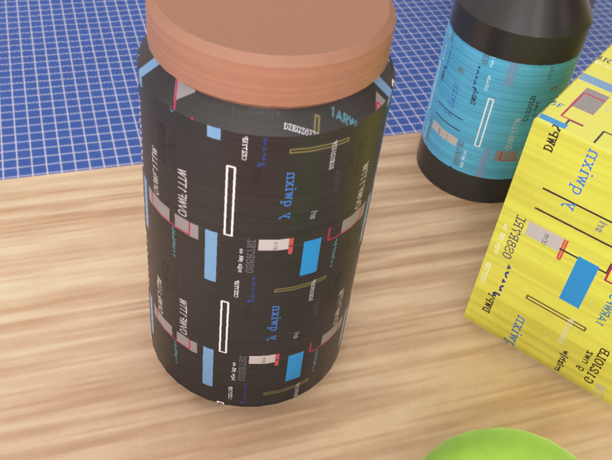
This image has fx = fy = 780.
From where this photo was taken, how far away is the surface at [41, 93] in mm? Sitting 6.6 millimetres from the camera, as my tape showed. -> Roughly 1471 millimetres. The 6.6 millimetres figure must have the wrong number or unit.
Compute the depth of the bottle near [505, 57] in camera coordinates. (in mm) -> Roughly 322 millimetres.
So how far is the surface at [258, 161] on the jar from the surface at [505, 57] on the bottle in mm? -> Roughly 164 millimetres.
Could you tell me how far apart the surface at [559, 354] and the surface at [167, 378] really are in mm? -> Roughly 146 millimetres.
